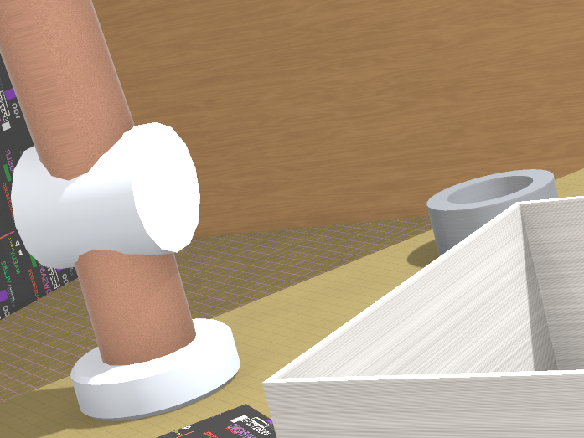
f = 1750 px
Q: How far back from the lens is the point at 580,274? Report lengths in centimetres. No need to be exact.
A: It's about 112 cm away.
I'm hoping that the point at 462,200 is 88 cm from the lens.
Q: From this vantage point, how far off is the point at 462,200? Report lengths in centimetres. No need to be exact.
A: Roughly 154 cm.
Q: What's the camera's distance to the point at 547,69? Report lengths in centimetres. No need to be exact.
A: The camera is 457 cm from the point at 547,69.
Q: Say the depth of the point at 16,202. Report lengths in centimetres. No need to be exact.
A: 129 cm, roughly.
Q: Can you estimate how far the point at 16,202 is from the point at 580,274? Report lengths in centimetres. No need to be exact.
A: My estimate is 43 cm.
